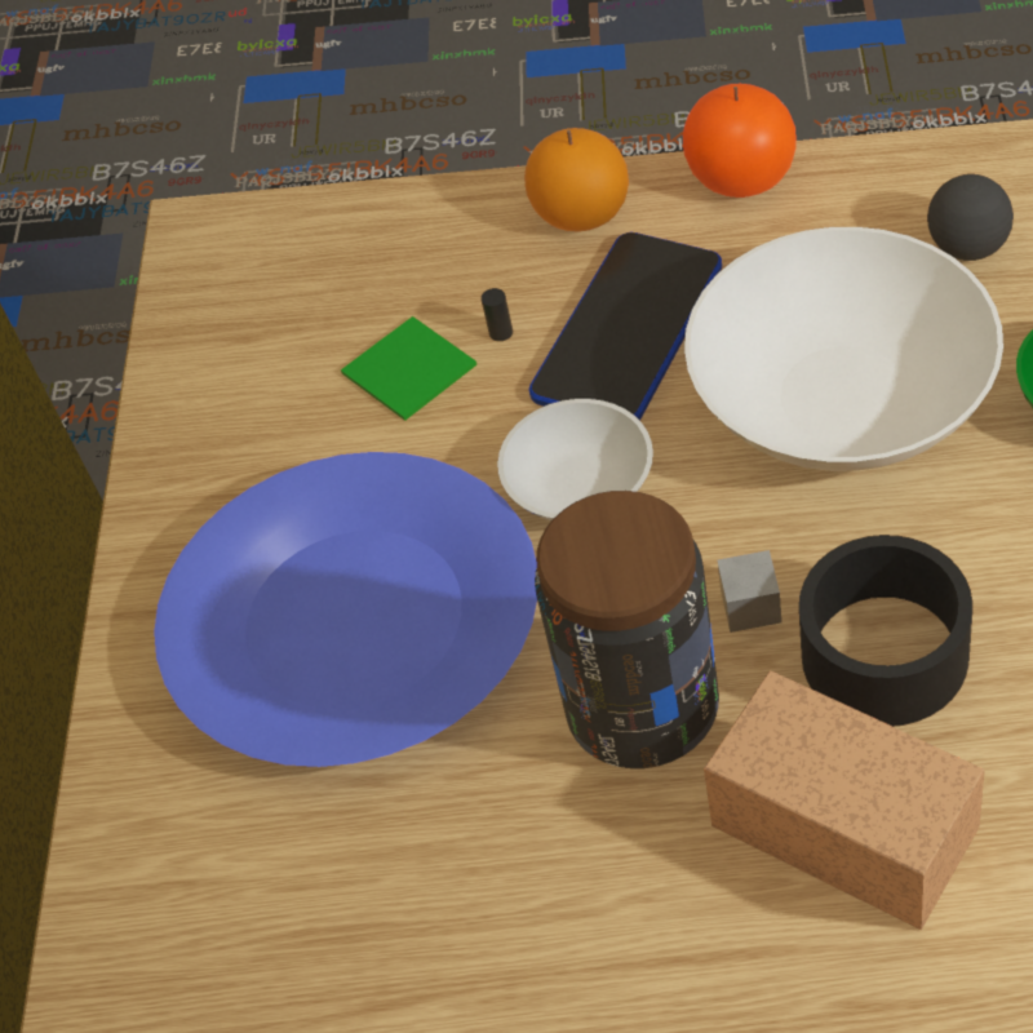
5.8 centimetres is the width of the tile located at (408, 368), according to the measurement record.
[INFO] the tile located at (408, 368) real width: 5.8 centimetres.
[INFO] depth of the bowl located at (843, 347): 117.8 centimetres.
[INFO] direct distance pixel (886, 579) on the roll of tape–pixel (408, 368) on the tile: 33.8 centimetres.
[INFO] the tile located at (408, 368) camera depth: 118.1 centimetres.
